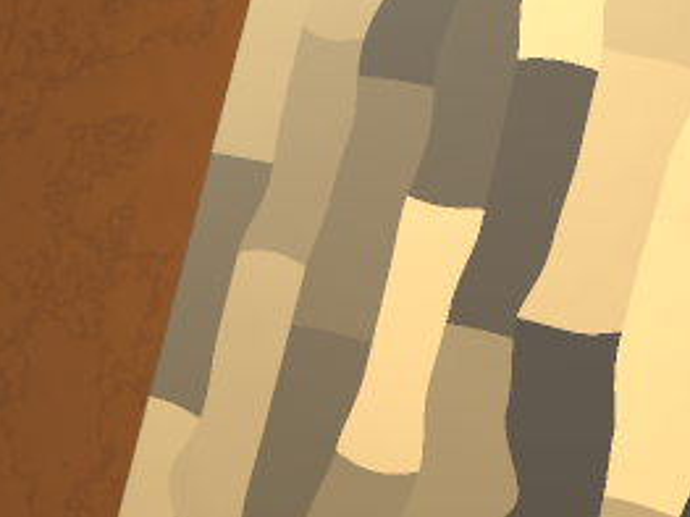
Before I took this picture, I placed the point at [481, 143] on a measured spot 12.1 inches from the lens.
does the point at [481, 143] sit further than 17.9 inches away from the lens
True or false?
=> false
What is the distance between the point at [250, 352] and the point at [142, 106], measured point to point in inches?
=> ~32.2 inches
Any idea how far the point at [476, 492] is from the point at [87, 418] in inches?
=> ~33.4 inches
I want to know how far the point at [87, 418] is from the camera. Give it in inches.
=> ~42.1 inches
